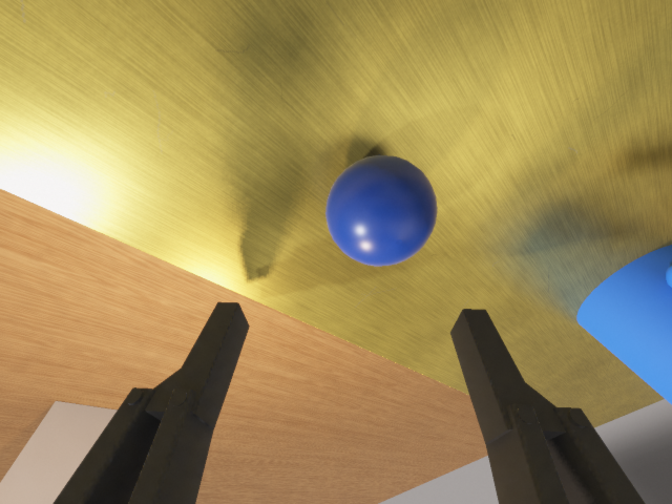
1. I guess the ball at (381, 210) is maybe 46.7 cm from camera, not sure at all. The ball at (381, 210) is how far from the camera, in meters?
about 0.075 metres
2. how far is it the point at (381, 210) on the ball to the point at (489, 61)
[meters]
about 0.07 metres
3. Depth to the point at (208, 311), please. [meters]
about 1.115 metres
